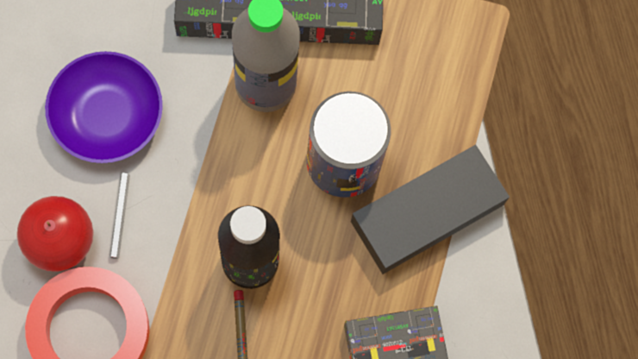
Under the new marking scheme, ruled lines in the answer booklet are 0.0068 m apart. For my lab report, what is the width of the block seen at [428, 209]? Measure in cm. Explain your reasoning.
Distance ≈ 123.6 cm
Endpoints: (413, 179), (446, 237)
Apparent span = √((446 − 413)² + (237 − 179)²) = 67 px
Focal length ≈ 1300 px
Physical span = distance × apparent span / focal length = 123.6 × 67 / 1300 = 6.4 cm
